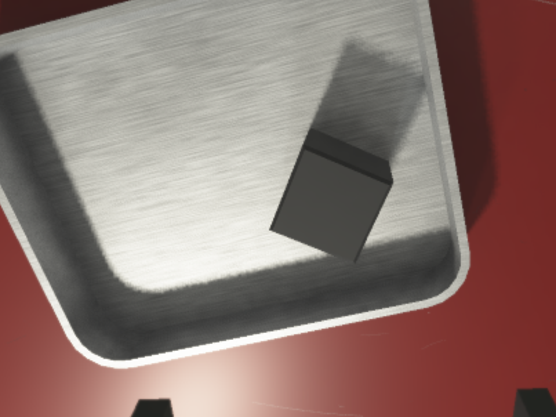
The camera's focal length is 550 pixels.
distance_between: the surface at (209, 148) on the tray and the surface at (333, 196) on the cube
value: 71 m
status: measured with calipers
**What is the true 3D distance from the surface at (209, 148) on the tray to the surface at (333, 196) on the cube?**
I think there's been a mix-up: it looks like 71 millimetres, not 71 m.

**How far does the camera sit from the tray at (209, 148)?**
264 millimetres.

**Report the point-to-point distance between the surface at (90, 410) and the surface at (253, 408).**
93 millimetres.

